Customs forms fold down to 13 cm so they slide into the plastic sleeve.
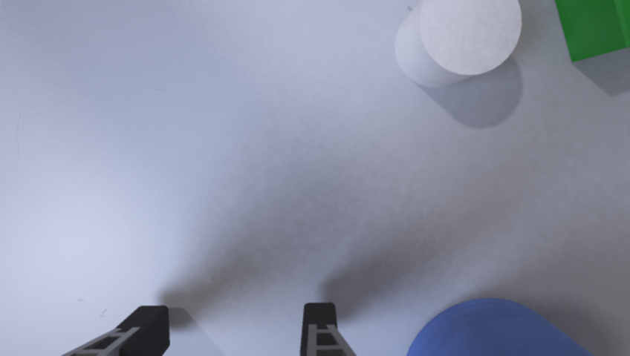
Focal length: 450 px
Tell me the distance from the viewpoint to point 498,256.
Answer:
About 15.9 cm.
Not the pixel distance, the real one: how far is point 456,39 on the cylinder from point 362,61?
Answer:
I get 3.8 cm.
